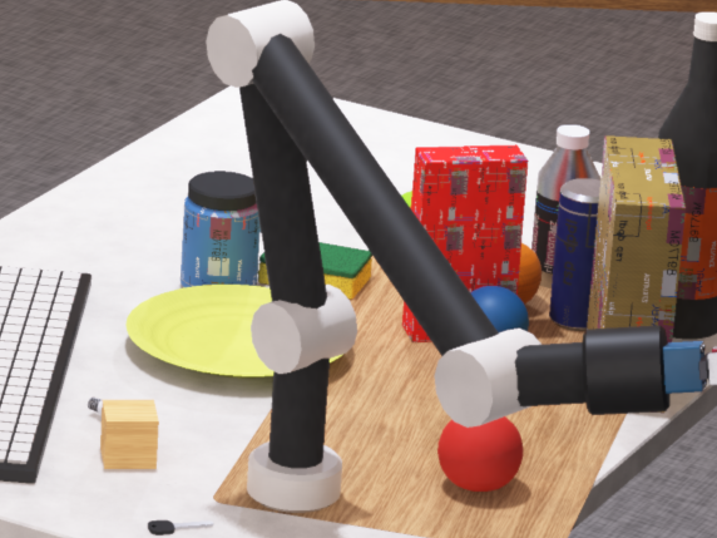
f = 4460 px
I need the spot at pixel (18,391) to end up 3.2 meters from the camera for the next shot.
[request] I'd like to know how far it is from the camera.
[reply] approximately 3.88 meters
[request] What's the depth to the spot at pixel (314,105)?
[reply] approximately 3.57 meters
